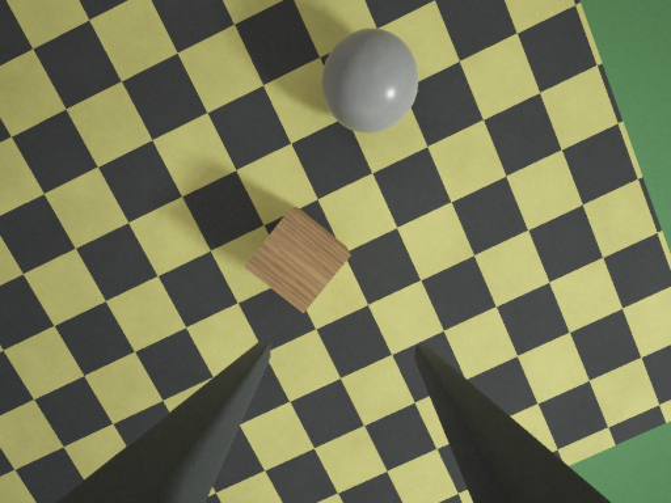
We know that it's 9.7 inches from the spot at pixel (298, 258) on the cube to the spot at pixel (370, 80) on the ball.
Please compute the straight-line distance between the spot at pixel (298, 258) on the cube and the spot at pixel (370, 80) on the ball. 9.7 inches
